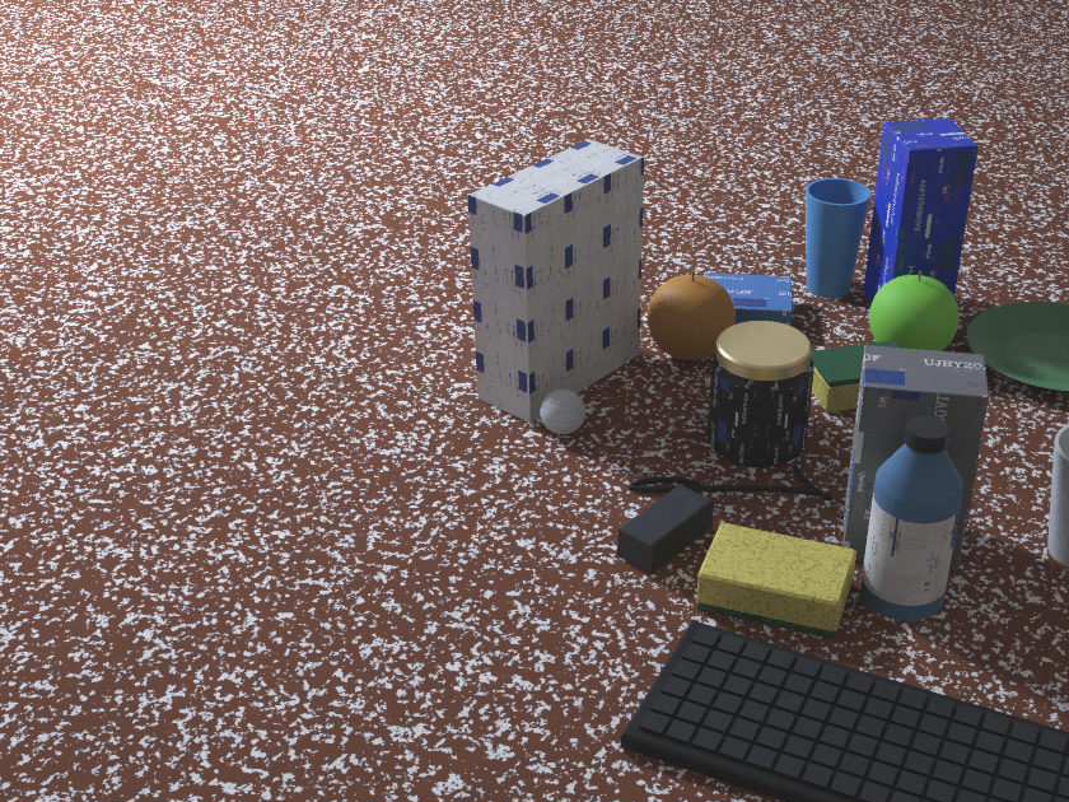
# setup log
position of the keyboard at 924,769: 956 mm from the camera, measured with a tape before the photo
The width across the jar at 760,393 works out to 83 mm.
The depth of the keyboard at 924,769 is 956 mm.
